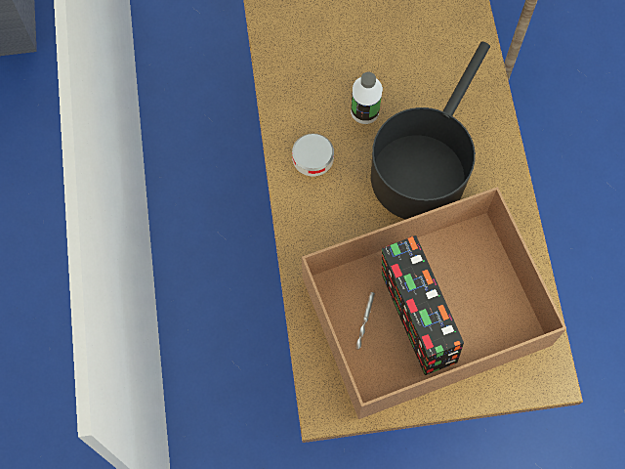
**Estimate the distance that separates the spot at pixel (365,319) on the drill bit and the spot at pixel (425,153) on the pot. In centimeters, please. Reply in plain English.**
I get 38cm.

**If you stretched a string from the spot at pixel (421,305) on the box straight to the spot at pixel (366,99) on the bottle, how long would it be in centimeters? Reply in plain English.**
Close to 46cm.

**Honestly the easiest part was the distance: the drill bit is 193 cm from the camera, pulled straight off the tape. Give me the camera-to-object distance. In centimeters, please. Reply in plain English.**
Depth: 193cm.

